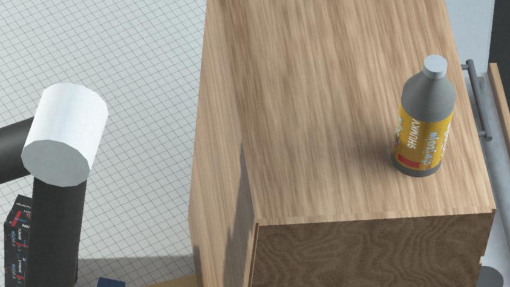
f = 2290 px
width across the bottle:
0.2 feet.
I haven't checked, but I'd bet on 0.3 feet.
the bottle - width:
0.2 feet.
